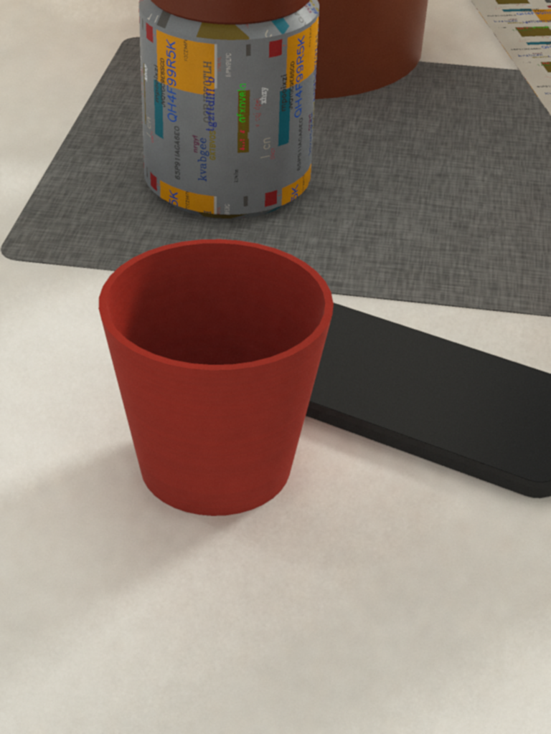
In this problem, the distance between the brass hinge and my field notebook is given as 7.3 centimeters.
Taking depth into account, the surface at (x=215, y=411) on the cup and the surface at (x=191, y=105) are 22.9 centimeters apart.
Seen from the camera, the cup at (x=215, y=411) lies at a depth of 48 centimeters.
